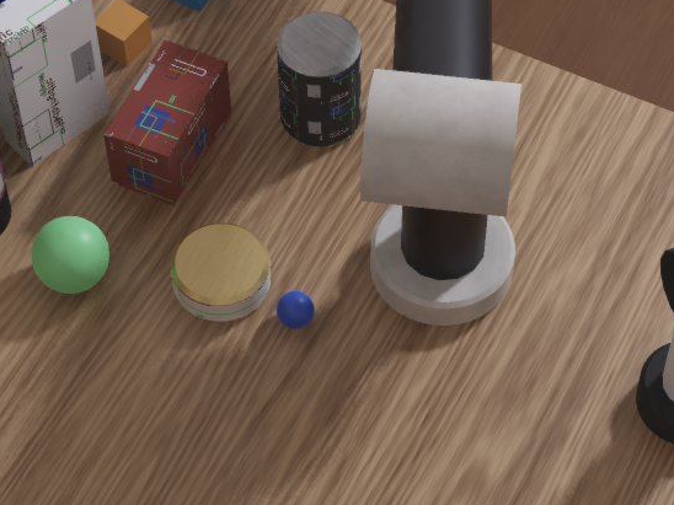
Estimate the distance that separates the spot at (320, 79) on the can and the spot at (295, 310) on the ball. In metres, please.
0.21 metres
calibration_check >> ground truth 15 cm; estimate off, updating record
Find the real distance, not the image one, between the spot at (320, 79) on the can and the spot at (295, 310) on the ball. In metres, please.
0.15 metres
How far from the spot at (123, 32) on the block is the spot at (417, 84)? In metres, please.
0.4 metres
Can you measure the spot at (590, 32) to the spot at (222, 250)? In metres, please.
0.81 metres
